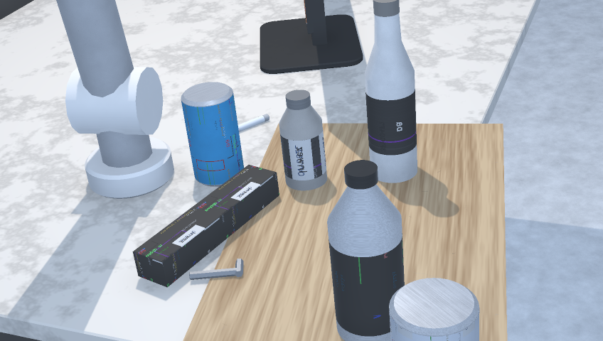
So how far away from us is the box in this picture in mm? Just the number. 1007
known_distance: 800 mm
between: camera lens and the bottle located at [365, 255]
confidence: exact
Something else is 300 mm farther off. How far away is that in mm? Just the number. 1100
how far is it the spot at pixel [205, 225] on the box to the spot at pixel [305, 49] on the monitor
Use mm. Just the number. 571
